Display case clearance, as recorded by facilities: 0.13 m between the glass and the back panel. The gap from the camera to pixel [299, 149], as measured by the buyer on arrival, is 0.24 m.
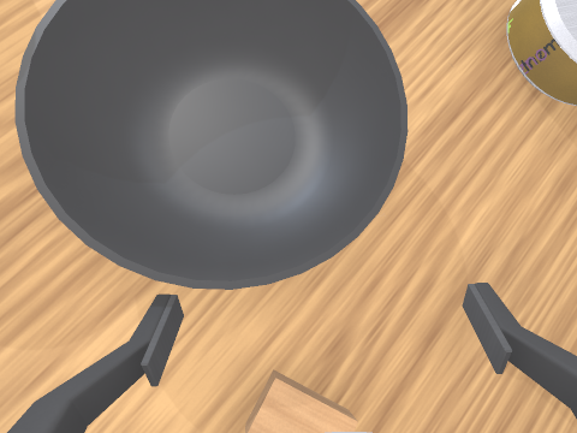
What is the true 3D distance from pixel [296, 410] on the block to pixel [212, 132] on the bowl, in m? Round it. 0.17 m
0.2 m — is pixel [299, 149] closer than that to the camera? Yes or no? no
